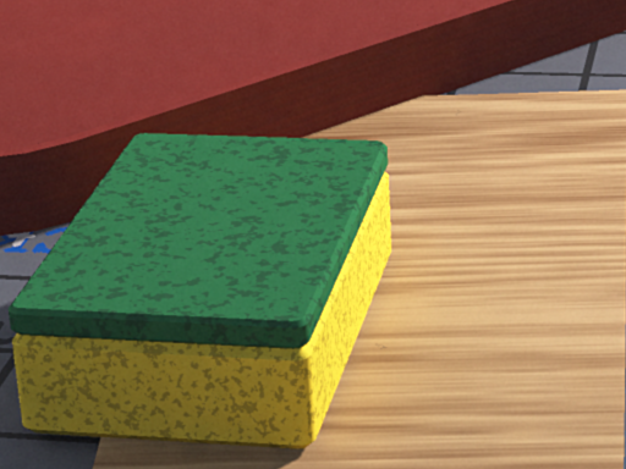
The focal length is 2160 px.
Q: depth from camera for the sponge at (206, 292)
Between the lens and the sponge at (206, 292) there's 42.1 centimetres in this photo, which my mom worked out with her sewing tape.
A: 42.1 centimetres
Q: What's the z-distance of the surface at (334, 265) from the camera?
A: 43.1 centimetres
